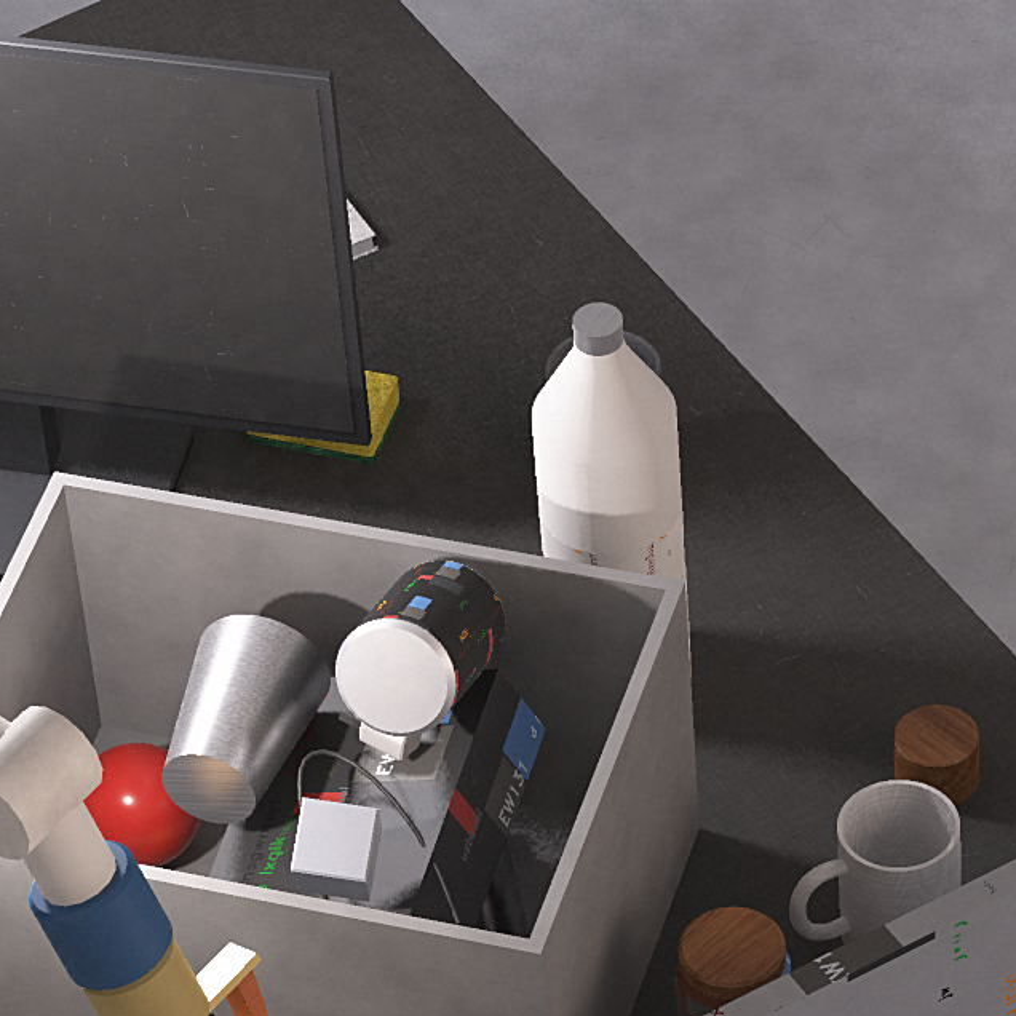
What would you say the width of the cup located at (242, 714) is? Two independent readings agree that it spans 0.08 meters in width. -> 0.08 meters
